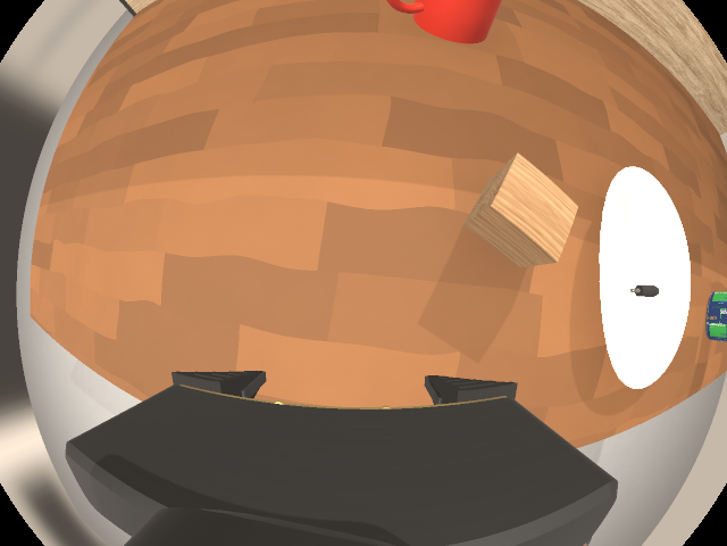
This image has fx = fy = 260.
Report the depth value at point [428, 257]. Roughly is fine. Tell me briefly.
It's roughly 15 cm from the lens.
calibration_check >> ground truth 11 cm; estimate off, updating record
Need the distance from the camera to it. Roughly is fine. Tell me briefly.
The stated value is 11 cm.
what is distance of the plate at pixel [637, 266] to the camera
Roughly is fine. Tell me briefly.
The depth is 10 cm.
